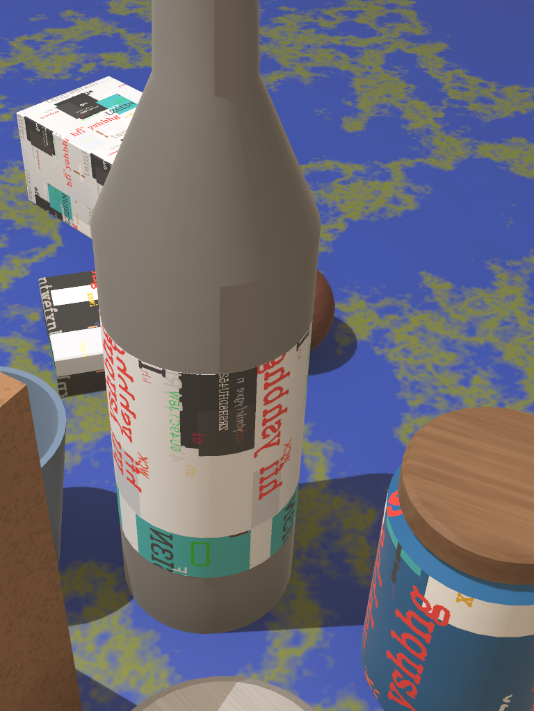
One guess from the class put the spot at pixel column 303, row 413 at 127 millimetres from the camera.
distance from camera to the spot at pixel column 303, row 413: 371 millimetres.
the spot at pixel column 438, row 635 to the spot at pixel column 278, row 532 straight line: 83 millimetres.
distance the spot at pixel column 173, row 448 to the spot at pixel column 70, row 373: 185 millimetres.
